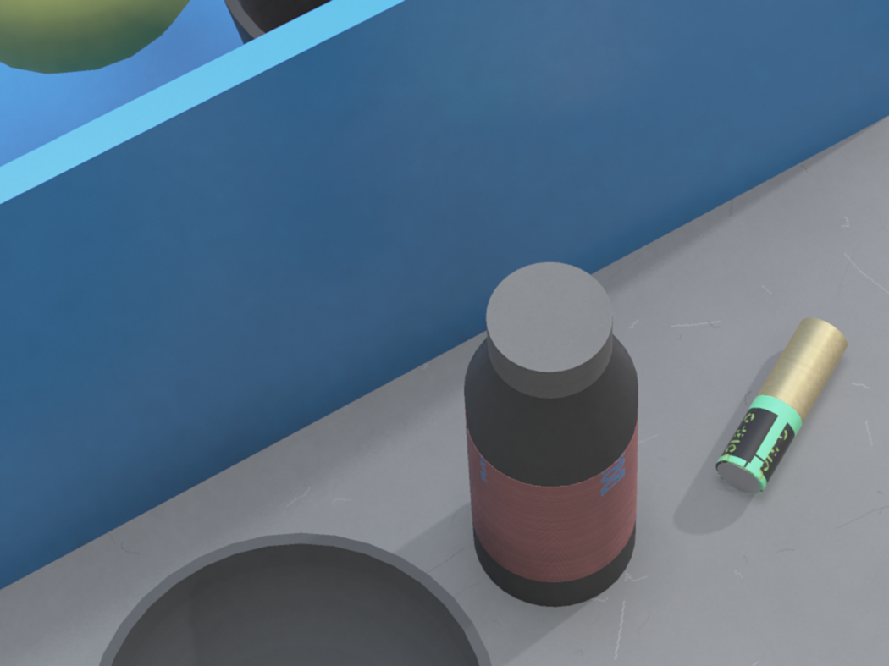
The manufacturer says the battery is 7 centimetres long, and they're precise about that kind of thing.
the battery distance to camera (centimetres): 132.9
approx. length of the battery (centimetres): 7
